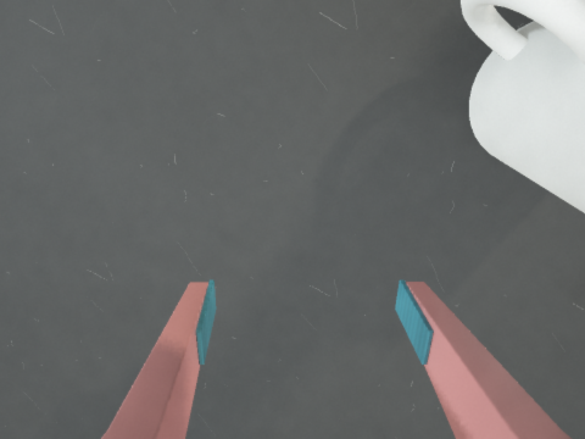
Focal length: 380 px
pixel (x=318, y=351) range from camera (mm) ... 266
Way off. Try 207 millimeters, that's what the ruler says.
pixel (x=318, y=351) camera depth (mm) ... 207
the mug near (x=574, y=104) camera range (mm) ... 89
